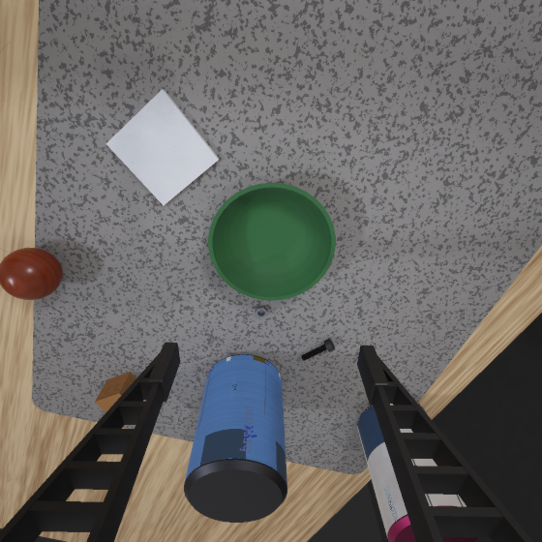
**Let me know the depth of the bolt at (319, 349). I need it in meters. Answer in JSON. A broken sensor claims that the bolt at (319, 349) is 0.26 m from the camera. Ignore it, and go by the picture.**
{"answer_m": 0.302}

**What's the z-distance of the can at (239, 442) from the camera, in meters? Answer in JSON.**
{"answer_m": 0.229}

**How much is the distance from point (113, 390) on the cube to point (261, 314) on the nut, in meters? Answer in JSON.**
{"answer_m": 0.157}

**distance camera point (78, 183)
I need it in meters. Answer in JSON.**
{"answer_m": 0.237}

